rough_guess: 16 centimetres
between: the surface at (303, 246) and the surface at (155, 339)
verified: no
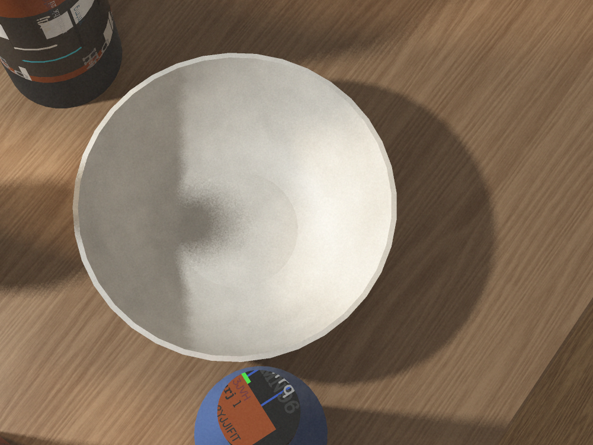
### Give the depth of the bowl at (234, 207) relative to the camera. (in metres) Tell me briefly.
0.615 m from the camera.

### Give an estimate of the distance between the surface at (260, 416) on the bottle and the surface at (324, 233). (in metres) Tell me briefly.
Around 0.26 m.

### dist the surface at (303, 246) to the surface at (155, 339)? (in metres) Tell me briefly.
Around 0.12 m.

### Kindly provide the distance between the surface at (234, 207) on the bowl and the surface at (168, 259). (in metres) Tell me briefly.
Just about 0.052 m.

